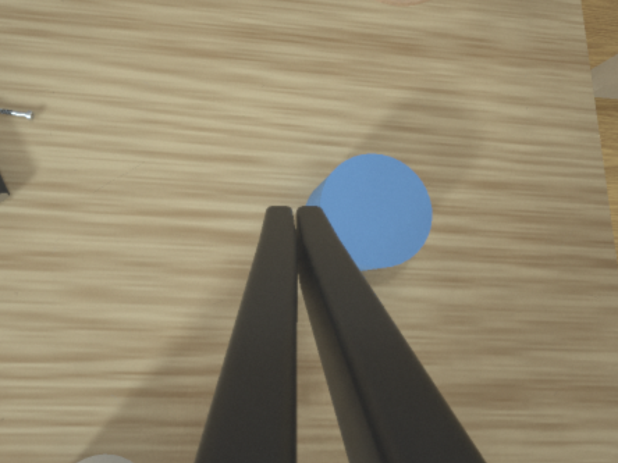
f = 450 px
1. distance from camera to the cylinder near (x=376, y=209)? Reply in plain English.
Close to 232mm.
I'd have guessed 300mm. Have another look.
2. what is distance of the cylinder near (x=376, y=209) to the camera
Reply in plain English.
232mm.
